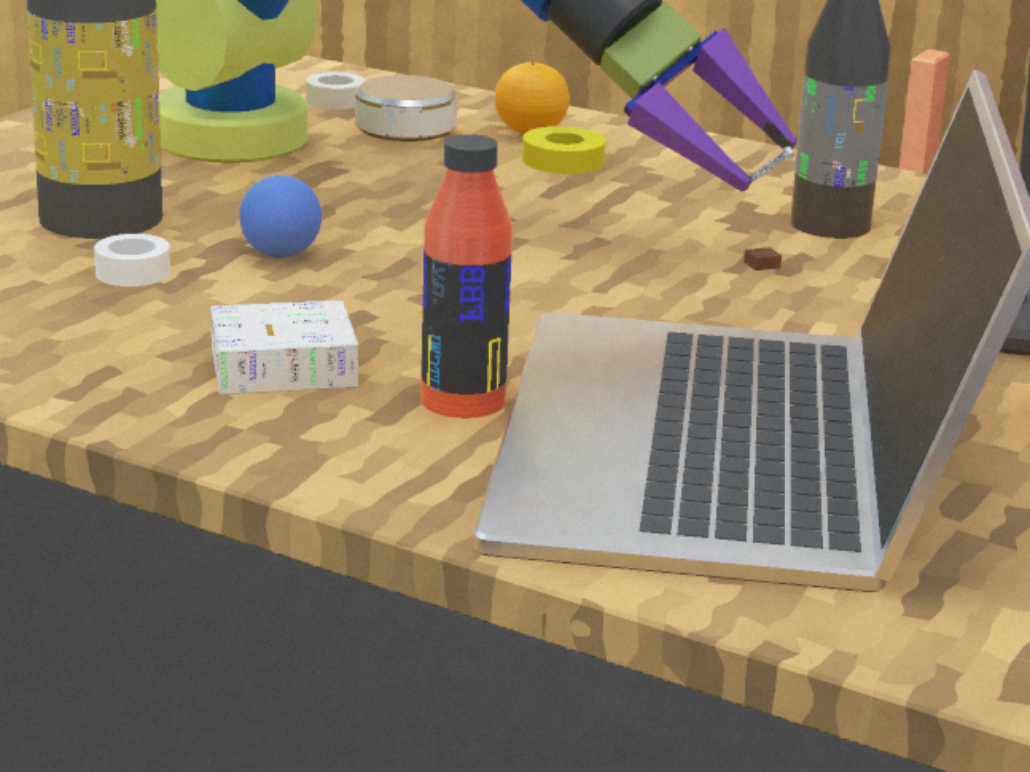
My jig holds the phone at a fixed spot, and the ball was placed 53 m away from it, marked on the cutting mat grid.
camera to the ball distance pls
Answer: 53 m can't be right. It looks like about 52.7 in.
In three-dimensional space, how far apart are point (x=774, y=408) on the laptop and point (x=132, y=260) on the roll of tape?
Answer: Around 17.4 in.
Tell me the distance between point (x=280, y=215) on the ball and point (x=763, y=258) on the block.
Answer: Around 13.2 in.
